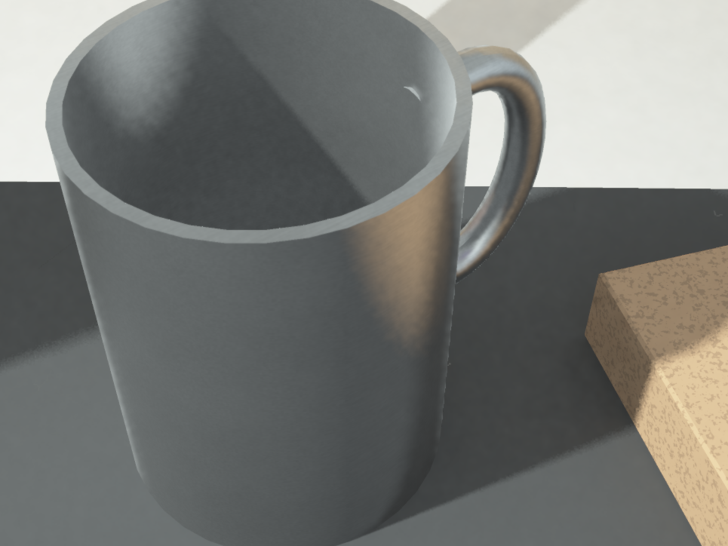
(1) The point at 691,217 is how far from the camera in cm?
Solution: 33
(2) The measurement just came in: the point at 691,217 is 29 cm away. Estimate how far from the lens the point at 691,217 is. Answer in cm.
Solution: 29
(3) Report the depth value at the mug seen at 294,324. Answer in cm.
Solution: 17
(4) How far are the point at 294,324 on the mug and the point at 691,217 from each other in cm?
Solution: 16
